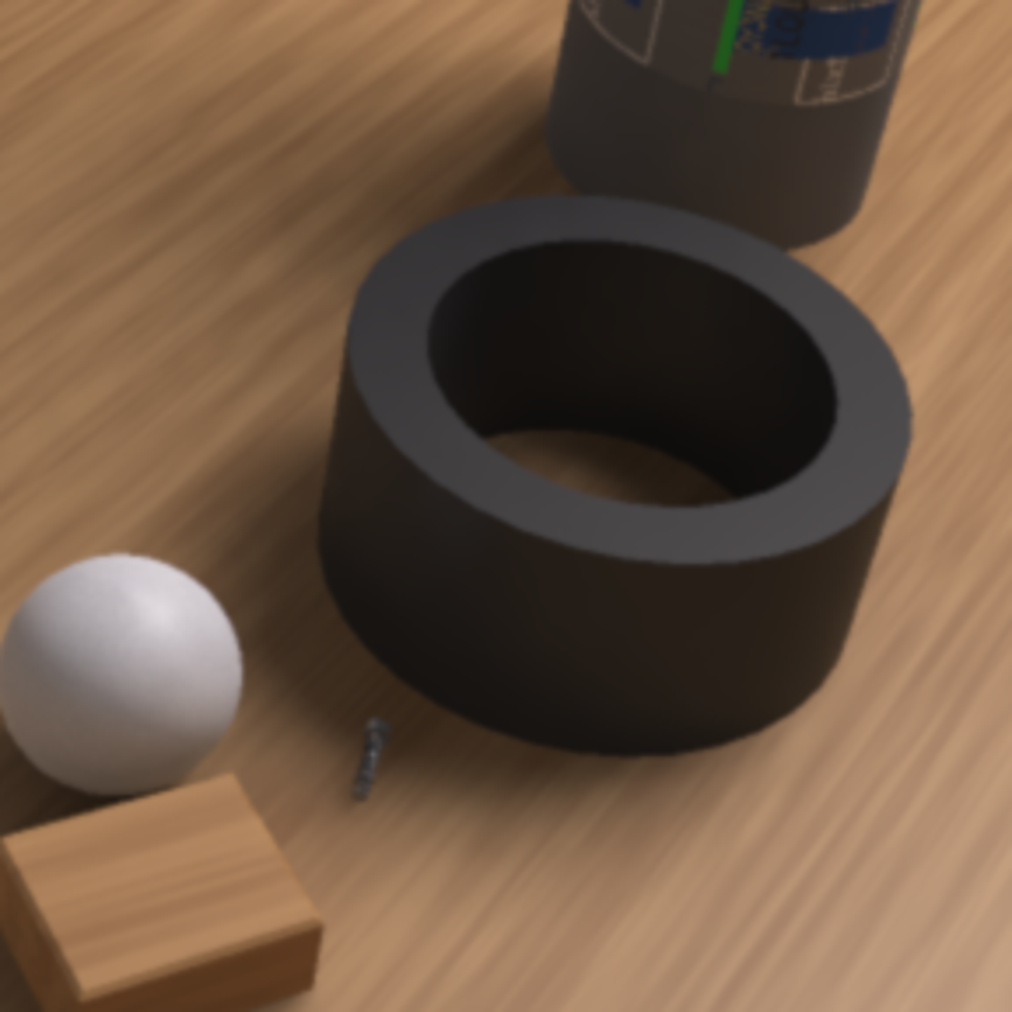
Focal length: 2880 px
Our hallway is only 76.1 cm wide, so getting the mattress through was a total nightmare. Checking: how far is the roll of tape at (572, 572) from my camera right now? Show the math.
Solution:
Physical size ≈ 9.9 cm
Opposite edges: (336, 390), (870, 561)
Size in pixels = √((870 − 336)² + (561 − 390)²) = 561 px
Distance = focal length × physical size ÷ size in pixels = 2880 × 9.9 ÷ 561 = 50.8 cm
